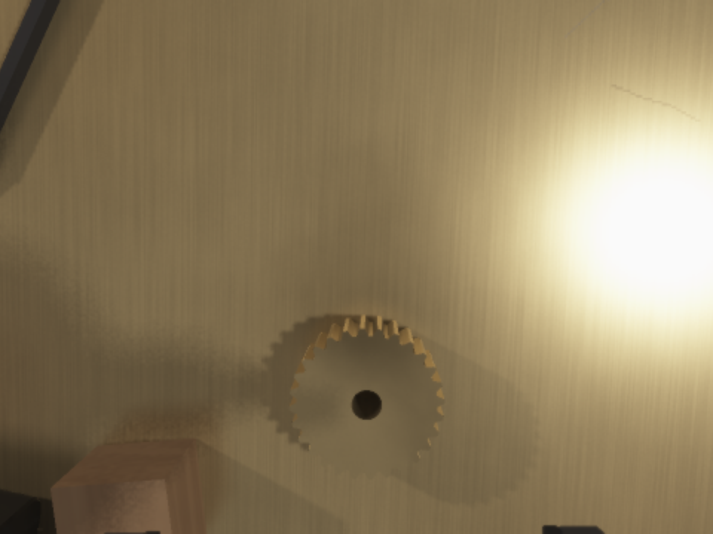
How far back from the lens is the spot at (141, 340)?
The spot at (141, 340) sits 19.8 cm from the camera.
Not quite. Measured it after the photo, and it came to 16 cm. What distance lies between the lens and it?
The camera sees the spot at (141, 340) at a depth of 16 cm.
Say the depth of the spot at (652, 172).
The spot at (652, 172) sits 15.3 cm from the camera.
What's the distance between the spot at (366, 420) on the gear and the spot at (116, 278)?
Measured in 3D, the distance from the spot at (366, 420) on the gear to the spot at (116, 278) is 6.6 cm.
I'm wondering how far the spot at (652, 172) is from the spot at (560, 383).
The vector from the spot at (560, 383) to the spot at (652, 172) has a length of 5.2 cm.
